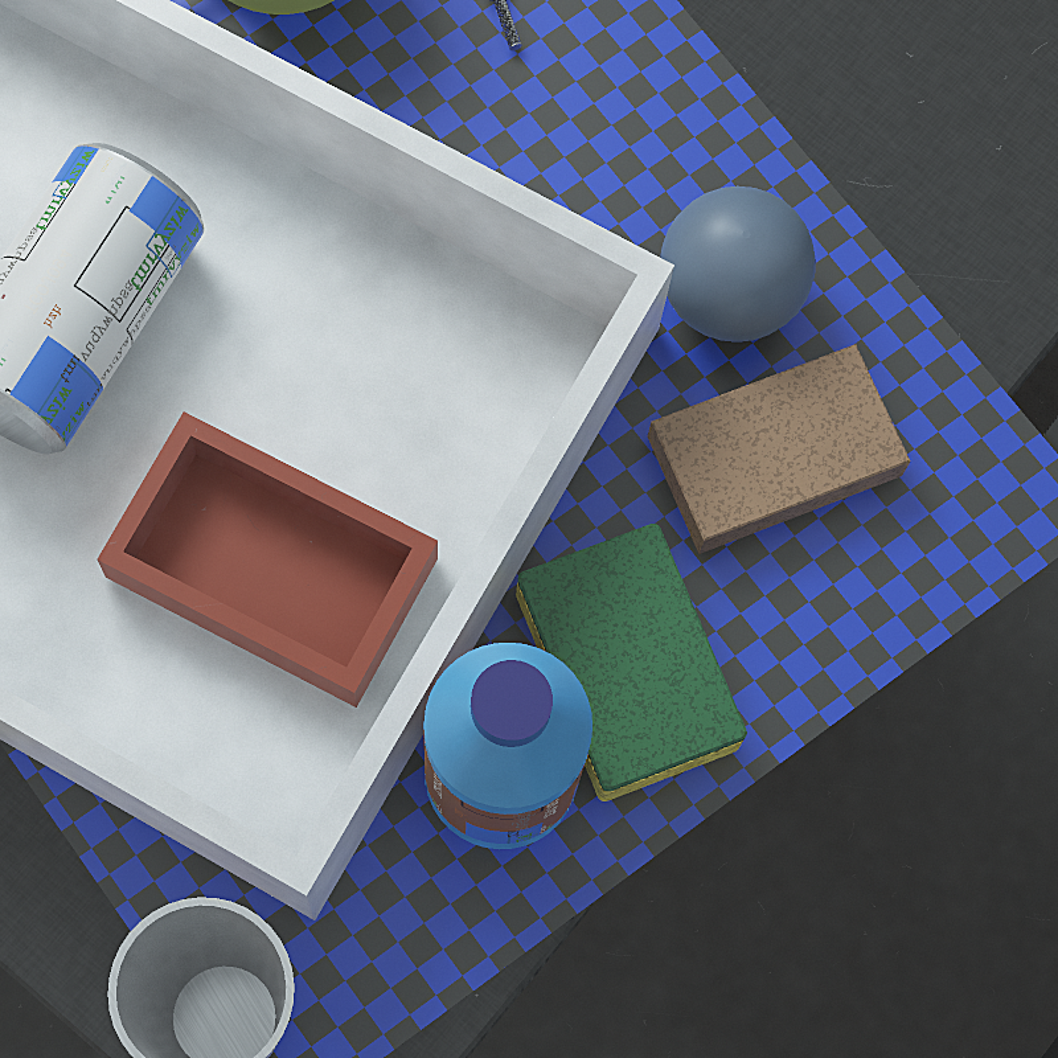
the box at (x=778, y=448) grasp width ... 6.1 cm
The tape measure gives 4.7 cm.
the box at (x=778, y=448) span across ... 4.7 cm
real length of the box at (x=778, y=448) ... 7.6 cm
